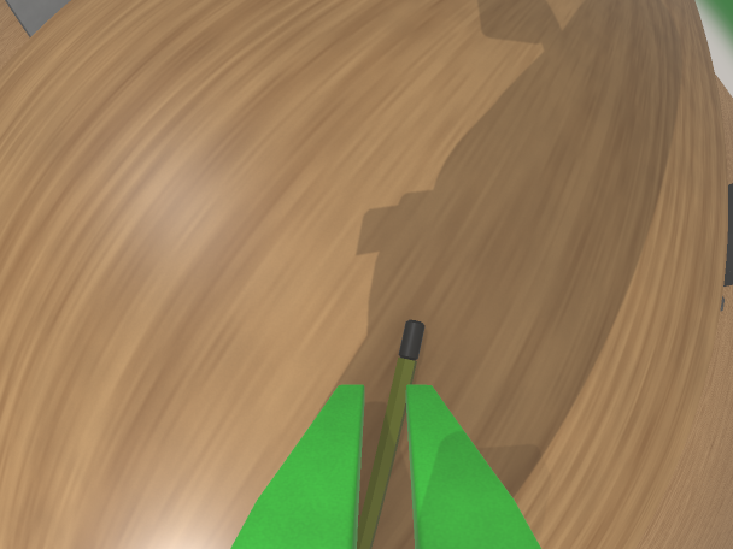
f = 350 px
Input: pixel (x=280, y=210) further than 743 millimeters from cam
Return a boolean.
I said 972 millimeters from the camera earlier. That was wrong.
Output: False.
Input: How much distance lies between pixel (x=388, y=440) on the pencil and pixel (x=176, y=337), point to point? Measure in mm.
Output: 87 millimeters.
